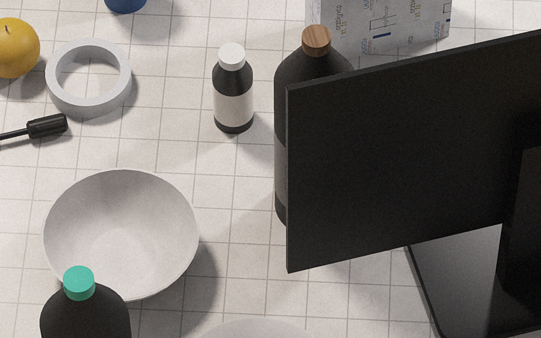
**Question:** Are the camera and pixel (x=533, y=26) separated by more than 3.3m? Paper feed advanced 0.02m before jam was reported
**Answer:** no

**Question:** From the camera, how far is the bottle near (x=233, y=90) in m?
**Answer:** 2.58m

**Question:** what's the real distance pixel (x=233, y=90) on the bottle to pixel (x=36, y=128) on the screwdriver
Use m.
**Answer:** 0.24m

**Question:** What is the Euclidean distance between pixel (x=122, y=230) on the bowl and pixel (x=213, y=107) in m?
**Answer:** 0.18m

